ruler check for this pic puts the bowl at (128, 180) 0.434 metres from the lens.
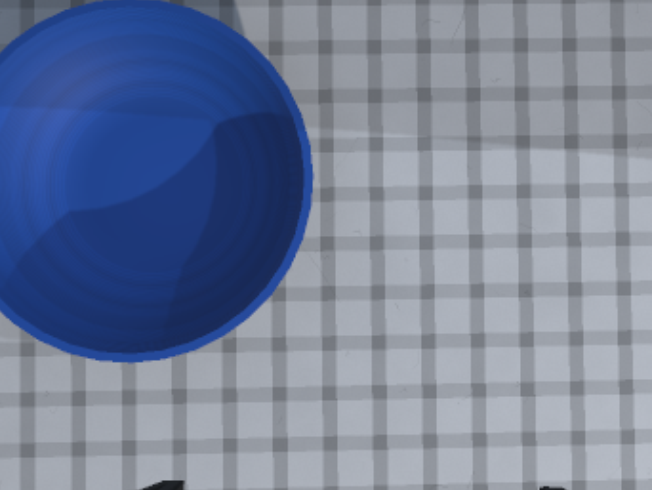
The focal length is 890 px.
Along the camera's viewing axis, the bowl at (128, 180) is 0.434 metres out.
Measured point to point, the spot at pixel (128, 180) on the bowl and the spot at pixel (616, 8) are 0.25 metres apart.
